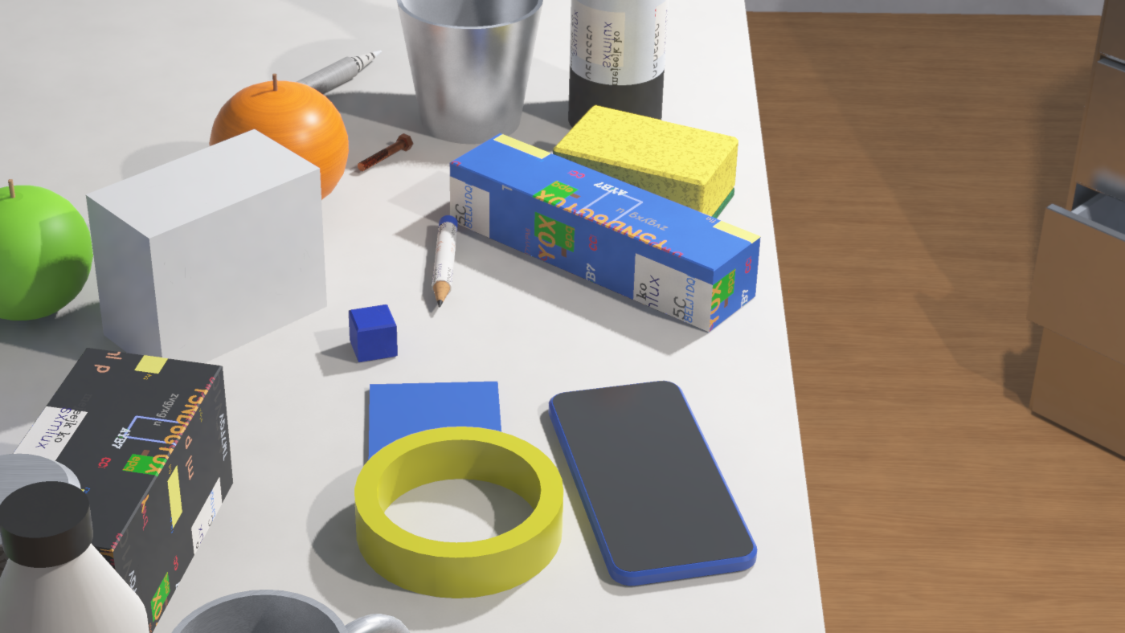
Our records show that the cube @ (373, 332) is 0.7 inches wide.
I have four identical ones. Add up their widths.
2.8 inches
